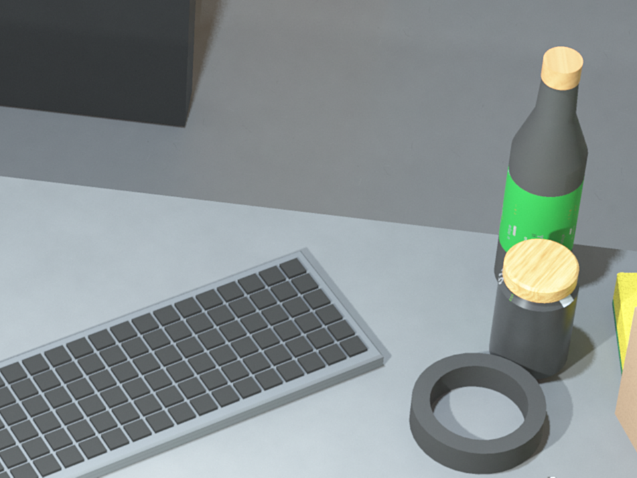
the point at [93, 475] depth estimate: 238 cm
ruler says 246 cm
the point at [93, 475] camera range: 246 cm
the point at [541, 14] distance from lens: 386 cm
